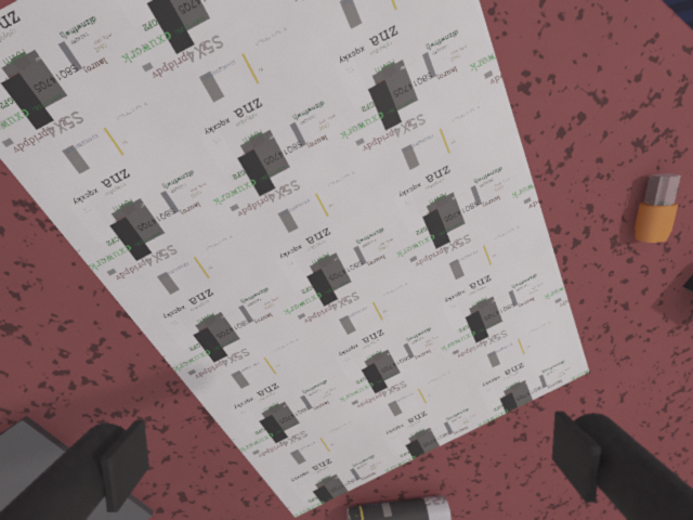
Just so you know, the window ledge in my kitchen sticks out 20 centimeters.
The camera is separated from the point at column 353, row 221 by 20 centimeters.
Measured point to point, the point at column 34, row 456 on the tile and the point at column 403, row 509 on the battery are 21 centimeters apart.
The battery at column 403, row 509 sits 26 centimeters from the camera.
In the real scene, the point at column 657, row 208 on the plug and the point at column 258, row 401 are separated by 24 centimeters, point to point.
